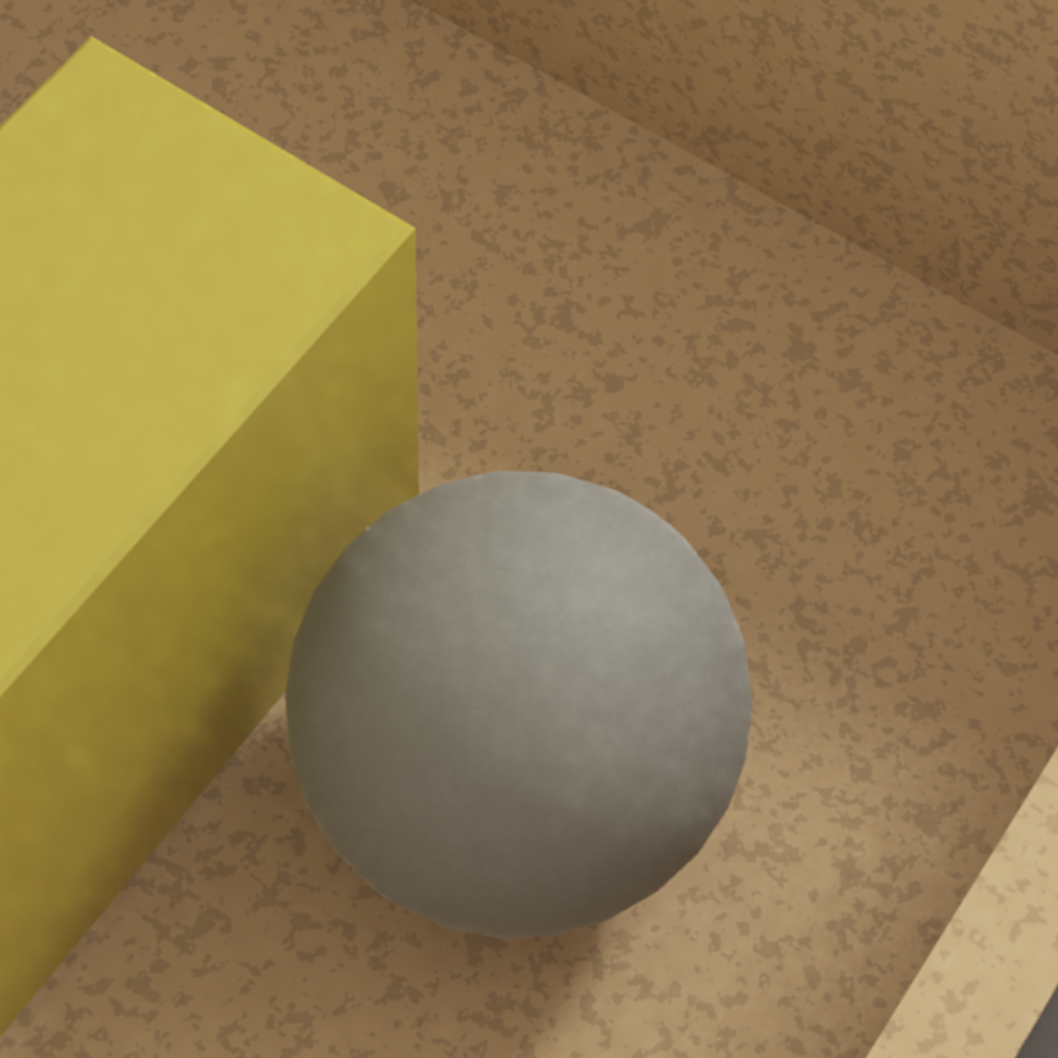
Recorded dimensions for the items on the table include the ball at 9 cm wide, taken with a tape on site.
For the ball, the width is 9 cm.
